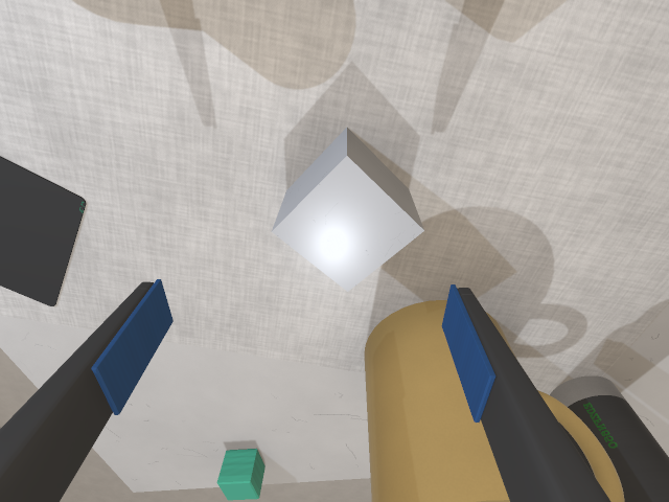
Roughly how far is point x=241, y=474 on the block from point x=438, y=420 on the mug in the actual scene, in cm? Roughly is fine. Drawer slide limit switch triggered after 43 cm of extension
roughly 20 cm
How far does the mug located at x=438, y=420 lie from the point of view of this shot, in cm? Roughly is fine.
roughly 15 cm
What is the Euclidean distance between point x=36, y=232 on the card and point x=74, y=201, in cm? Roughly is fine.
roughly 3 cm
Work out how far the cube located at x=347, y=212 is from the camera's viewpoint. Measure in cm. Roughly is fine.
roughly 14 cm
